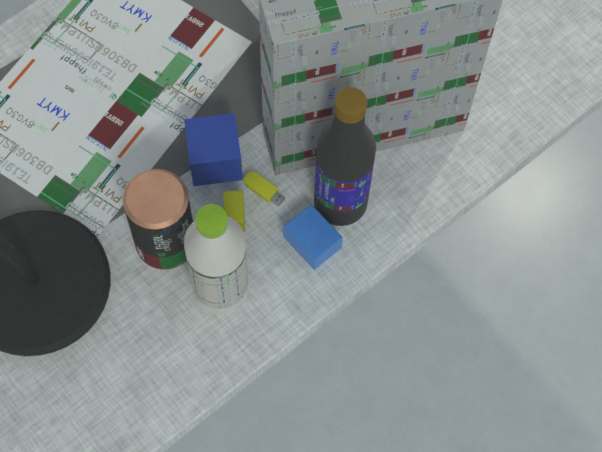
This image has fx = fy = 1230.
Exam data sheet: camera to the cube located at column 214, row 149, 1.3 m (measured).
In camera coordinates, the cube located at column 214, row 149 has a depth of 1.3 m.
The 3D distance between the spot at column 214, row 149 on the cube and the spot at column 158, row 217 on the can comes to 0.13 m.
